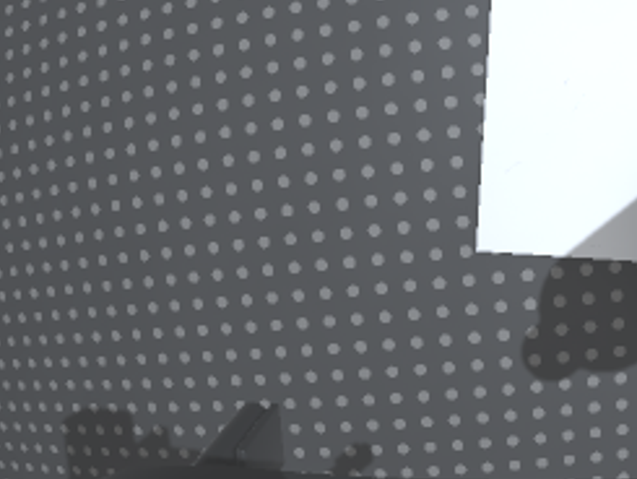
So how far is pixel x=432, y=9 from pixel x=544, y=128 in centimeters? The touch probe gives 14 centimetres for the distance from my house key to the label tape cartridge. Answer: 8.4
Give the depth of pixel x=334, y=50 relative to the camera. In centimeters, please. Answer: 32.5
